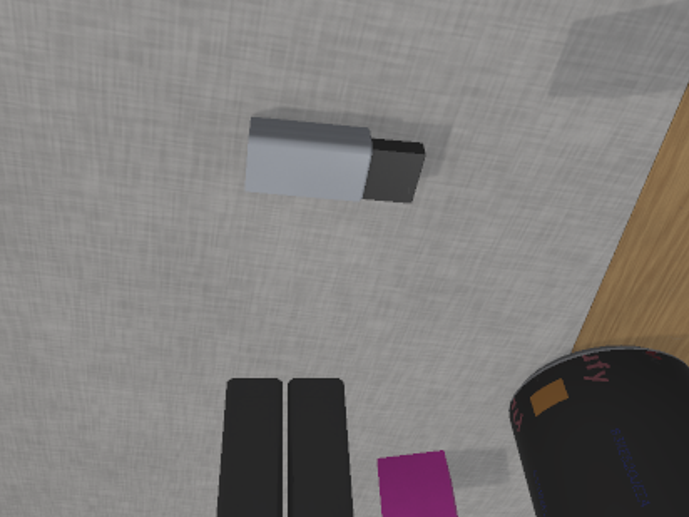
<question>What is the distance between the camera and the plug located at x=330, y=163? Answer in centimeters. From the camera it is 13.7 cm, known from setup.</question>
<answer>The plug located at x=330, y=163 is at a depth of 13.7 cm.</answer>
